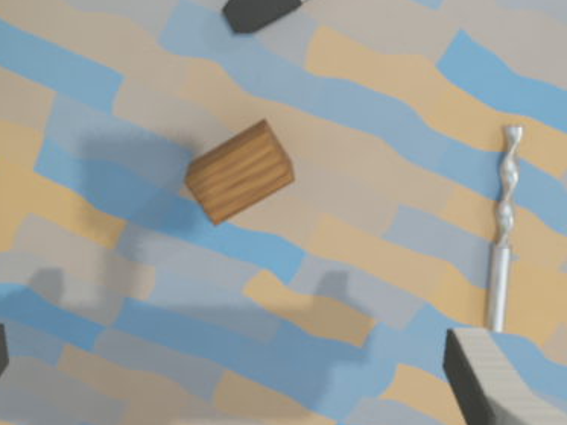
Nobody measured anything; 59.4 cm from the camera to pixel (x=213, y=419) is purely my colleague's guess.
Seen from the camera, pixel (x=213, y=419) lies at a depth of 28.8 cm.
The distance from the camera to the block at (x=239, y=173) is 22 cm.
